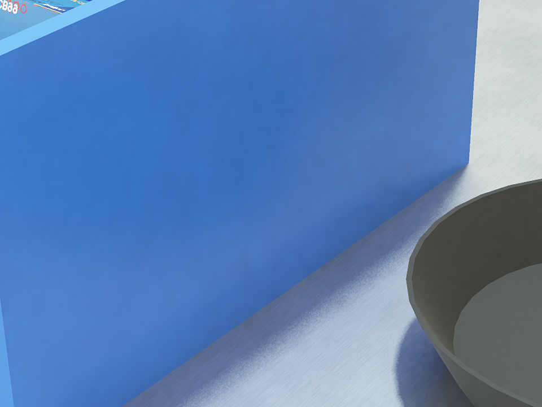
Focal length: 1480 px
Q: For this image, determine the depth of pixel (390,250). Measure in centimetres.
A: The depth is 89.5 cm.
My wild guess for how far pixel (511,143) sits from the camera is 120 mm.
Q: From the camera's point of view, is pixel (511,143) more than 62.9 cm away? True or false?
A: true
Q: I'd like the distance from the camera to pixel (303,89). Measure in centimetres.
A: Roughly 80.6 cm from the viewpoint.
